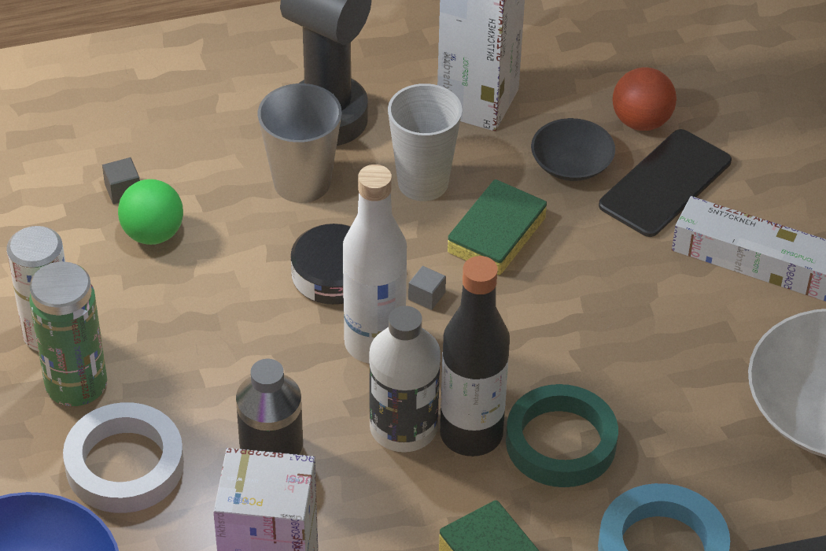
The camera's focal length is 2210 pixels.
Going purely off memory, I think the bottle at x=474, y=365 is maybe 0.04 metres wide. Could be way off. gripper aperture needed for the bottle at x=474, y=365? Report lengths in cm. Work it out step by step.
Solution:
Depth ~ 198.5 cm
Opposite edges: (443, 354), (508, 357)
Size in pixels = sqrt((508 - 443)**2 + (357 - 354)**2) = 65 px
True size = depth * size in pixels / focal length = 198.5 * 65 / 2210 = 5.8 cm
